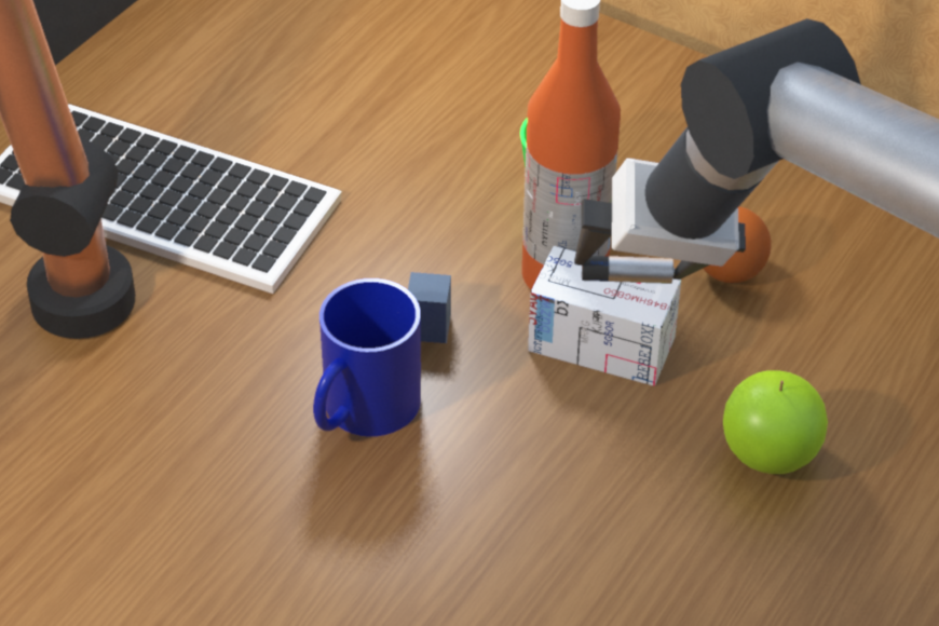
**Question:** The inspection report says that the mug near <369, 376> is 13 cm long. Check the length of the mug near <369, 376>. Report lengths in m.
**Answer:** 0.13

